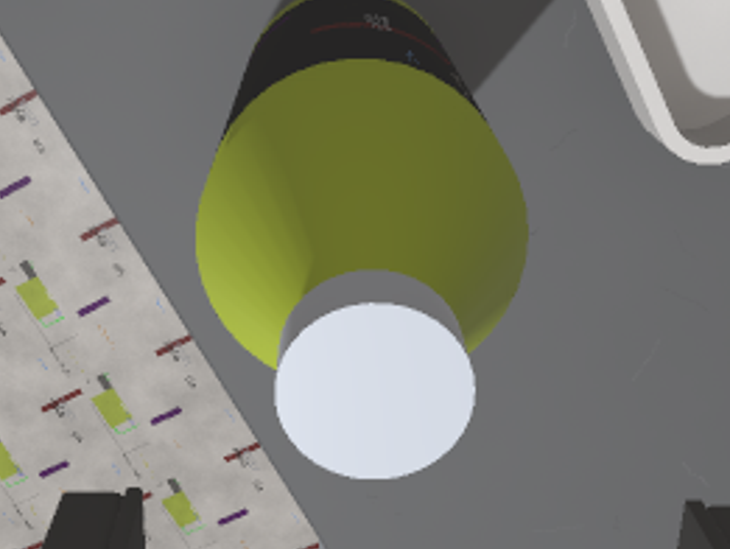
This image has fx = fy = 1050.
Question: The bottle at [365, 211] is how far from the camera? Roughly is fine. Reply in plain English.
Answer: Approximately 0.18 metres.

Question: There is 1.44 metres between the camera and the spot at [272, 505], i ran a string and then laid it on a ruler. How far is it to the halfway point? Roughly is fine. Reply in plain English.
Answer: It works out to 0.72 metres.

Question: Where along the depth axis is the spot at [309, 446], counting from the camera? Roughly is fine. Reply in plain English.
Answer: The camera is 0.16 metres from the spot at [309, 446].

